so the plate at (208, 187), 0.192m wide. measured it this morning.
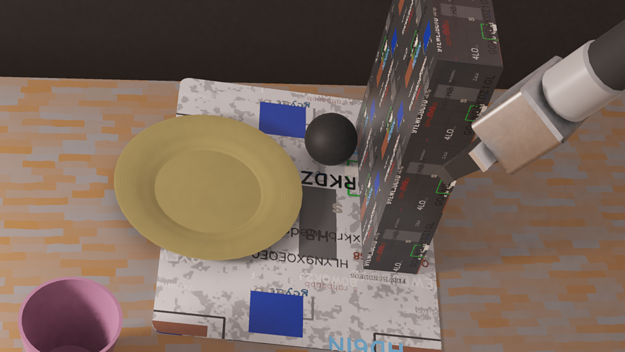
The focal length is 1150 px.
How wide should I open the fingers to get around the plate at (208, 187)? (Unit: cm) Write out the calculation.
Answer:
Real size ≈ 19.2 cm (as stated)
Answer: 19.2 cm
